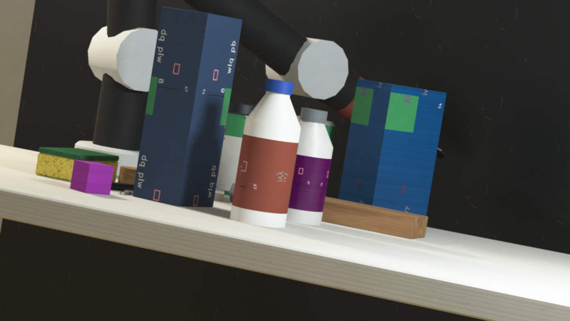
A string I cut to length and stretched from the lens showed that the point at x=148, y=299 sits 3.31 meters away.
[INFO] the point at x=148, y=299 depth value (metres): 3.31
